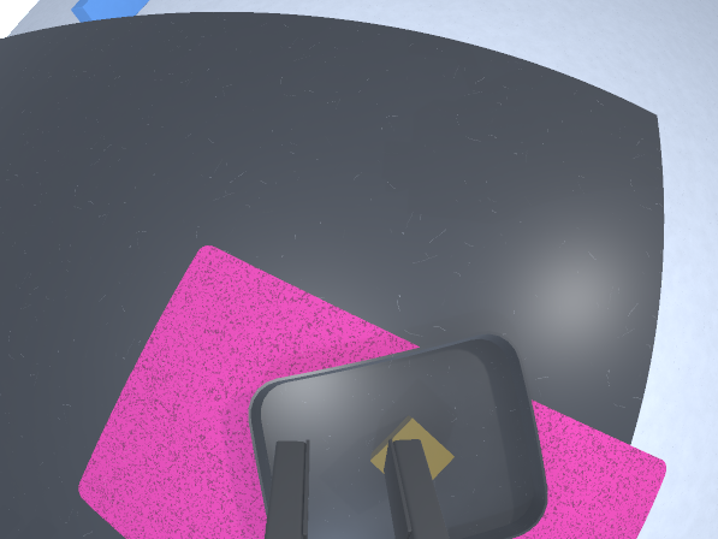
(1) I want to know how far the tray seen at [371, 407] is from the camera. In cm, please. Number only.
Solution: 33
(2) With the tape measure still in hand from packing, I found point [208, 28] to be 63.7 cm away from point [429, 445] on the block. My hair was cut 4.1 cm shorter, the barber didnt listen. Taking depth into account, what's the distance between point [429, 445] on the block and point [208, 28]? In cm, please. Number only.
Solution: 63.7
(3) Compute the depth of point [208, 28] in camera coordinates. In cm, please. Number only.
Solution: 51.5
